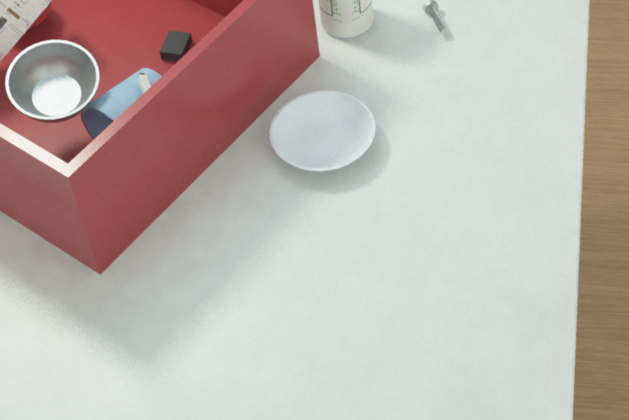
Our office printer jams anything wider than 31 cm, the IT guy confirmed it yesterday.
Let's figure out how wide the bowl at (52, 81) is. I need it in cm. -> For the bowl at (52, 81), the width is 11 cm.
